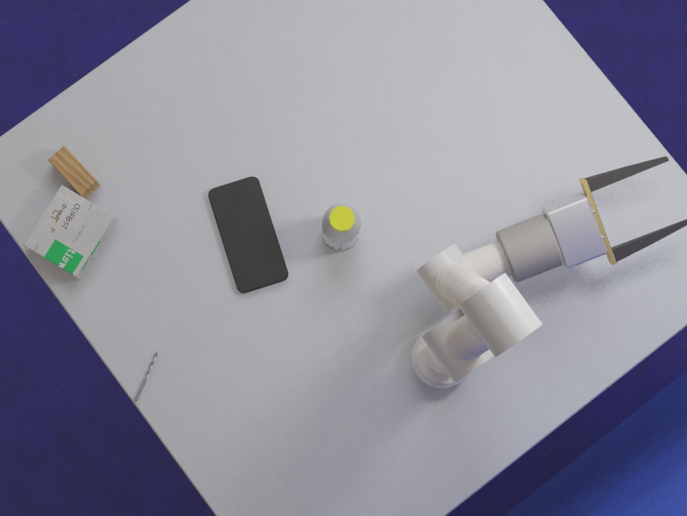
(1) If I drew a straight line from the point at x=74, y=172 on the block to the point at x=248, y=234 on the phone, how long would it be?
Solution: 0.8 ft
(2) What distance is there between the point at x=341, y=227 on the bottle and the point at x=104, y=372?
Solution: 2.9 ft
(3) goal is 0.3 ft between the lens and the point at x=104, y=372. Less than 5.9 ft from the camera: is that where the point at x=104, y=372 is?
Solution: no
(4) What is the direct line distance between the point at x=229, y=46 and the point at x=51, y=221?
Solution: 1.1 ft
